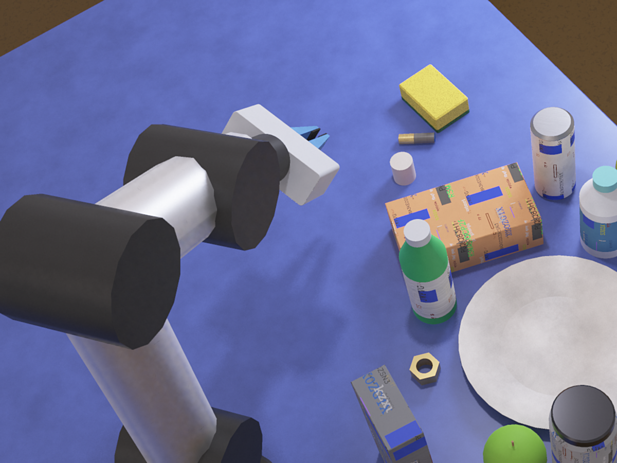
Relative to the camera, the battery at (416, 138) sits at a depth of 1.54 meters.
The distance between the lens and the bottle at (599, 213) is 1.32 meters.
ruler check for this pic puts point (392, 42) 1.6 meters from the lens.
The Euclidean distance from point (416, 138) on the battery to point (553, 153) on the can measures 0.22 meters.
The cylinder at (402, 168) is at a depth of 1.43 meters.
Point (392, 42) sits 1.6 meters from the camera.
